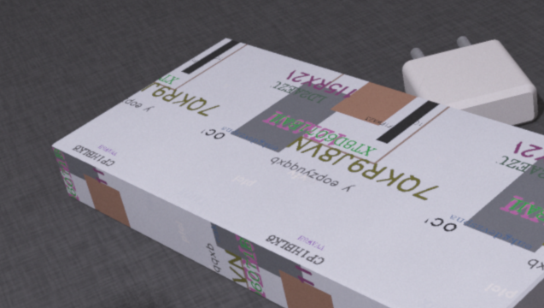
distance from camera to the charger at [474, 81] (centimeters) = 40
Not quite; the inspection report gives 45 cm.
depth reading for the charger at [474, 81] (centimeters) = 45
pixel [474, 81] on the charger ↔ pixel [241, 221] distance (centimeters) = 12
